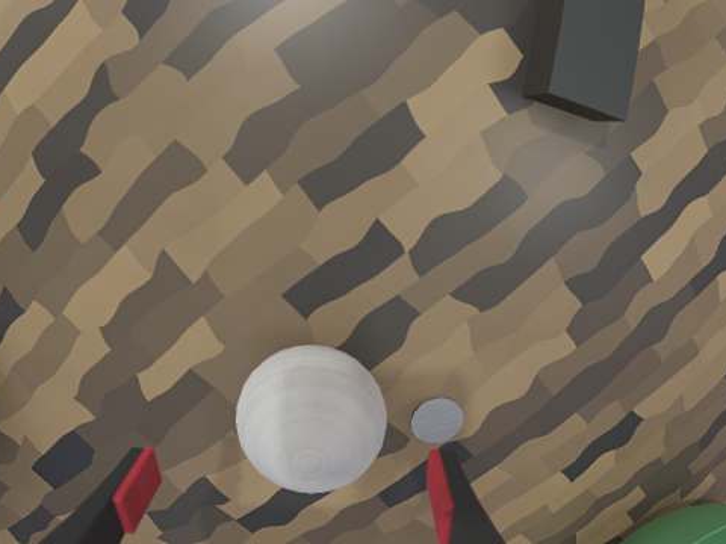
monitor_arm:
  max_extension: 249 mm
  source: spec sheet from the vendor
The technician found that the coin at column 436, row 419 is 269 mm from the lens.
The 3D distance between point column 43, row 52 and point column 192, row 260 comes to 141 mm.
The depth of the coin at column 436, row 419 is 269 mm.
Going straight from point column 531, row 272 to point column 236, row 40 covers 191 mm.
